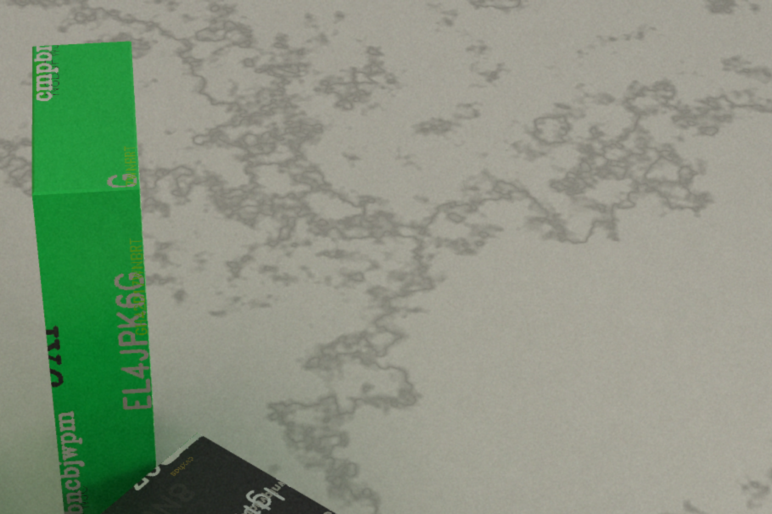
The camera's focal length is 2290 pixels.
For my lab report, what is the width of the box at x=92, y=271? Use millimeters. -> 35
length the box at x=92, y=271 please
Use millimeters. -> 173
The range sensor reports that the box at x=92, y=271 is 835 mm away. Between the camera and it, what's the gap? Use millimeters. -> 835
